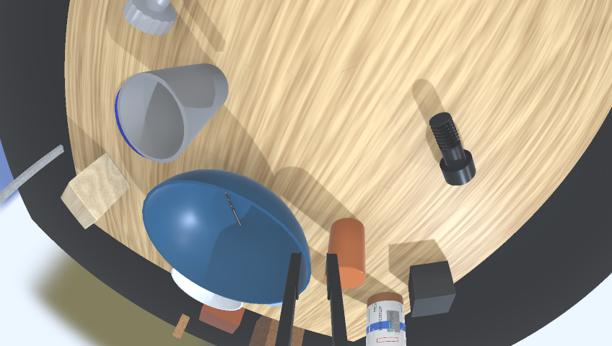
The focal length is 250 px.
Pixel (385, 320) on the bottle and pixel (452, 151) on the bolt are 24.9 cm apart.
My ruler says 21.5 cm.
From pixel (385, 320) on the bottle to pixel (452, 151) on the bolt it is 21.5 cm.
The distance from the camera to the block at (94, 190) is 20.9 cm.
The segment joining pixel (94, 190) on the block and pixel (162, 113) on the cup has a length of 15.5 cm.
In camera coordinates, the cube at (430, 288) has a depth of 22 cm.
